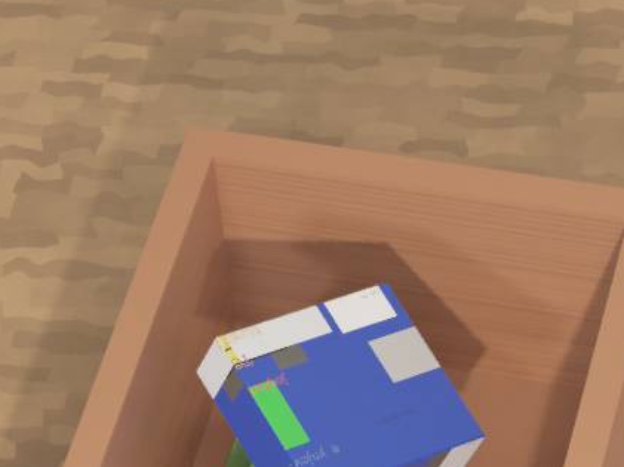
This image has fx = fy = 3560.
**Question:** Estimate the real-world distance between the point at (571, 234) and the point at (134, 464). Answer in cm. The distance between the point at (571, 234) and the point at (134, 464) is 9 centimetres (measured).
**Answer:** 9

